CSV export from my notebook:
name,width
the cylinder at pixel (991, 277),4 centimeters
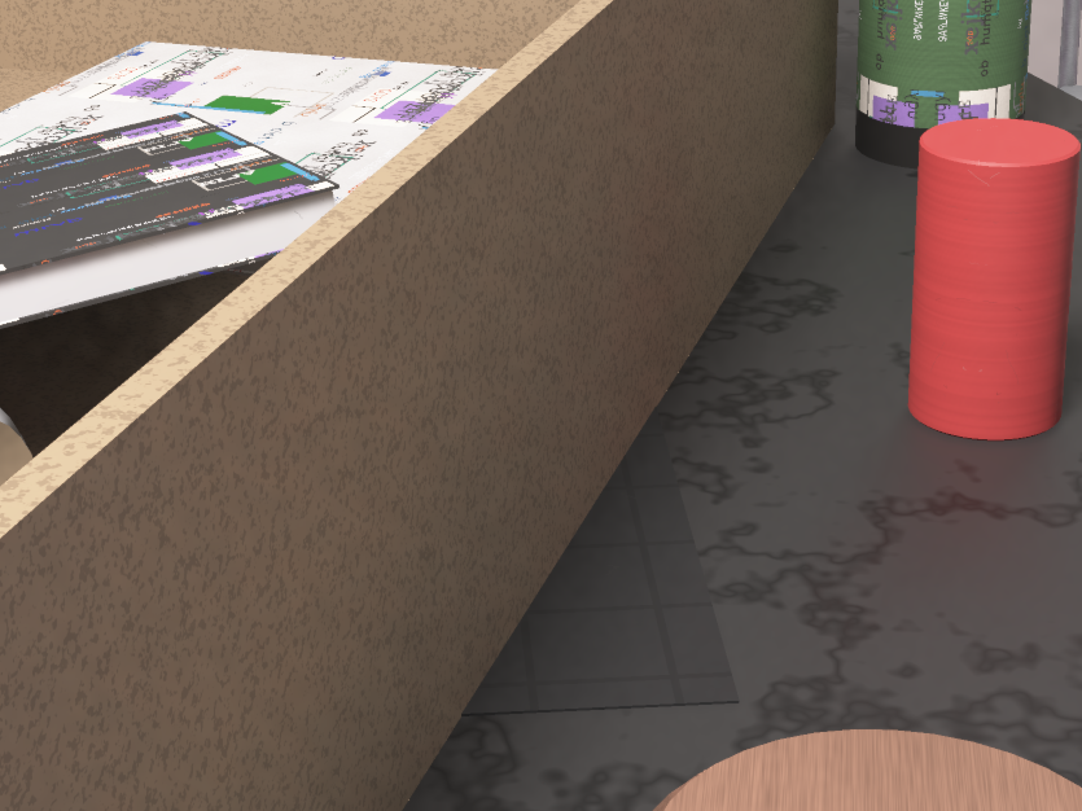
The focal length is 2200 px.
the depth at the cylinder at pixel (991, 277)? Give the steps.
Physical size ≈ 4.0 cm (given)
Edges: (913, 275), (1070, 282)
Size in pixels = sqrt((1070 - 913)^2 + (282 - 275)^2) = 157 px
Depth = focal length * physical size / size in pixels = 2200 * 4.0 / 157 = 56.1 cm
